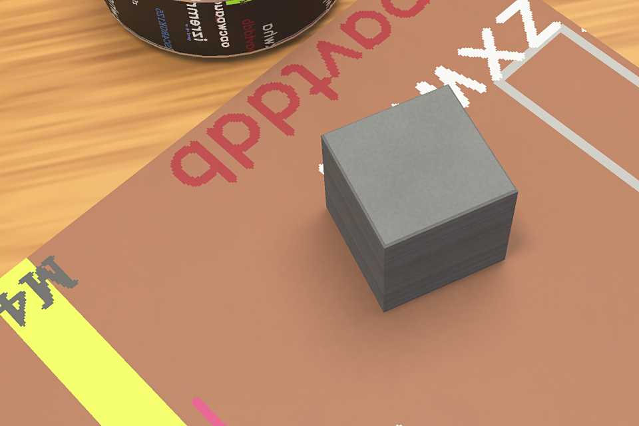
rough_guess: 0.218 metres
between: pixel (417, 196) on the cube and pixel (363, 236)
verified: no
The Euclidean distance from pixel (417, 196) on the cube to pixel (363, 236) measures 0.02 metres.
